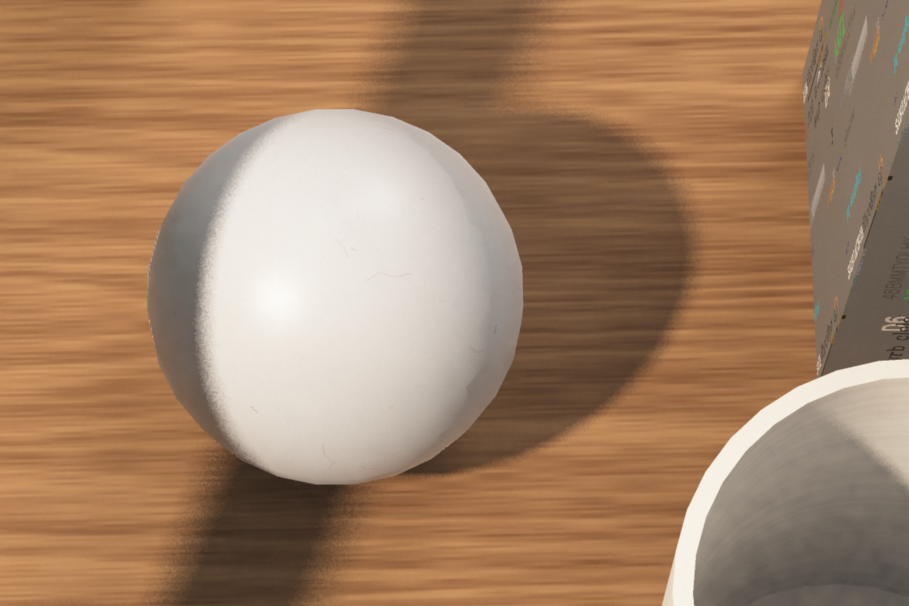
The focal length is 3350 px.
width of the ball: 2.6 inches
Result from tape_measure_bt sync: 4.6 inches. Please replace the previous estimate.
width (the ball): 4.6 inches
